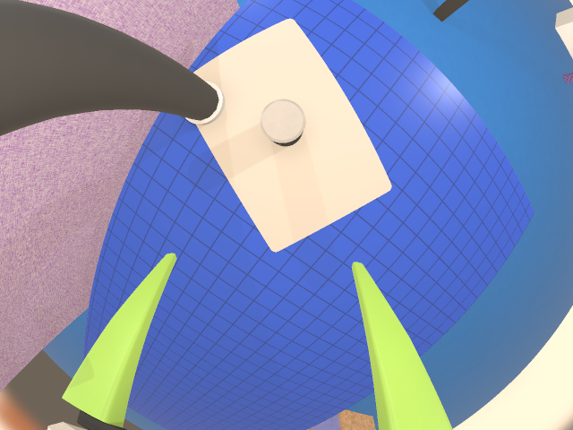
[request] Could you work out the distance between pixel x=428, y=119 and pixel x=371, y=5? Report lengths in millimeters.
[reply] 1106 millimeters.
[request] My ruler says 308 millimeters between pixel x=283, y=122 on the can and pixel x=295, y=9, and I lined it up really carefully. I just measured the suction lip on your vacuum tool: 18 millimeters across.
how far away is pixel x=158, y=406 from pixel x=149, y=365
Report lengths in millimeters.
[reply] 350 millimeters.
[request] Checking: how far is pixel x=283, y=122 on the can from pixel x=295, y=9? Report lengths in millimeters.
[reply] 308 millimeters.
